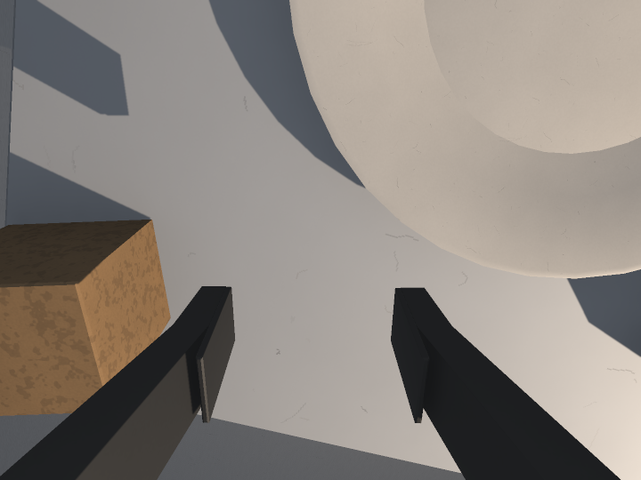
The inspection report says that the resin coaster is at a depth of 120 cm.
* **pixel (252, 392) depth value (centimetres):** 22.9
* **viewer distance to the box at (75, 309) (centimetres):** 13.5
